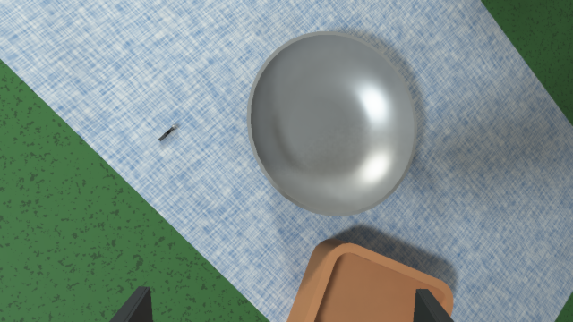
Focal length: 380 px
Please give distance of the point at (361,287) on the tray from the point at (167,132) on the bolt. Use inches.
8.5 inches
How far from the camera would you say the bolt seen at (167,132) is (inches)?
11.7 inches
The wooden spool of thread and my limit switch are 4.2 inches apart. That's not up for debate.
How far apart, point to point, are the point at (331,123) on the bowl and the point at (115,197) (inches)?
7.5 inches
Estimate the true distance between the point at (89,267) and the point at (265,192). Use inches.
5.7 inches
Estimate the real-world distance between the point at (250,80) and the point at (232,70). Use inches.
0.7 inches
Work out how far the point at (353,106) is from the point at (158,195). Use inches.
7.4 inches
